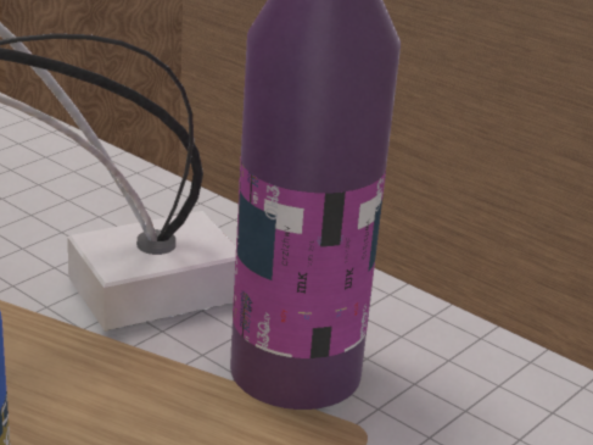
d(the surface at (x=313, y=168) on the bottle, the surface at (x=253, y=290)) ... 9.7 cm
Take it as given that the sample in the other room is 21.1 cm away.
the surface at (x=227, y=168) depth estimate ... 299.6 cm
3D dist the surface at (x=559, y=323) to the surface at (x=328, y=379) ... 178.9 cm
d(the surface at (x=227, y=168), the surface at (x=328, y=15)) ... 236.1 cm
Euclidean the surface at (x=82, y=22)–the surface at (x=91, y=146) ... 110.5 cm
